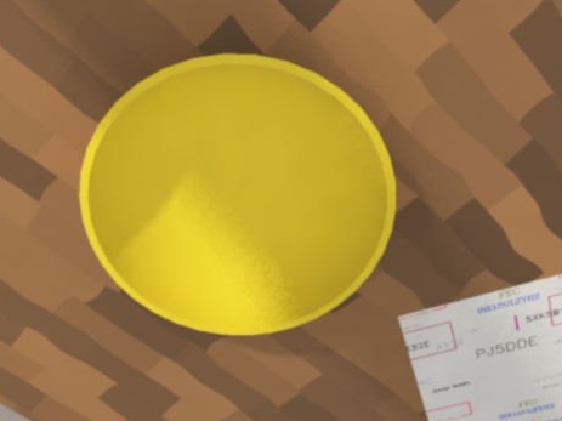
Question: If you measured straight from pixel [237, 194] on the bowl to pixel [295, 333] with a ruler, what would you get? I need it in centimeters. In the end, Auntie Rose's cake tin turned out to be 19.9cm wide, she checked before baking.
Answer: About 8.1cm, straight-line.

